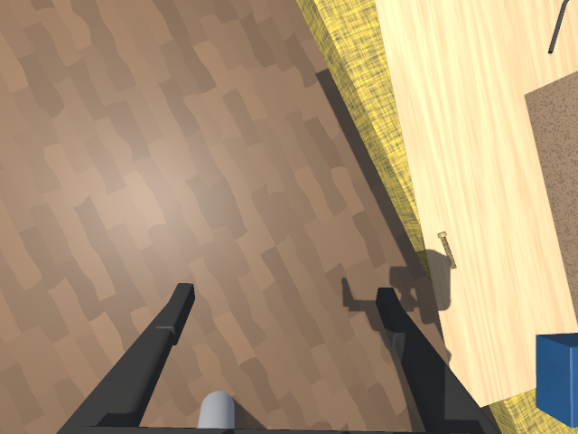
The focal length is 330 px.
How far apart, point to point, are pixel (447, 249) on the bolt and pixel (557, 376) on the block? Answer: approximately 123 millimetres
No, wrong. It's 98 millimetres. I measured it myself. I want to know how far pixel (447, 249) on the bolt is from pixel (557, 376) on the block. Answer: 98 millimetres
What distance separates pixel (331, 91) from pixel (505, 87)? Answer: approximately 614 millimetres
